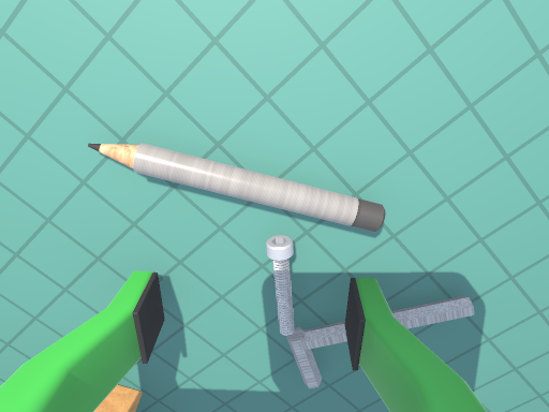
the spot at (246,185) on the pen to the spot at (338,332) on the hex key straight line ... 70 mm.
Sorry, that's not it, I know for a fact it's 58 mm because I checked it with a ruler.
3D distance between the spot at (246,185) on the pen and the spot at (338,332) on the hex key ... 58 mm.
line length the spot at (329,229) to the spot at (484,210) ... 43 mm.
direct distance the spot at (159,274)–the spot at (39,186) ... 42 mm.
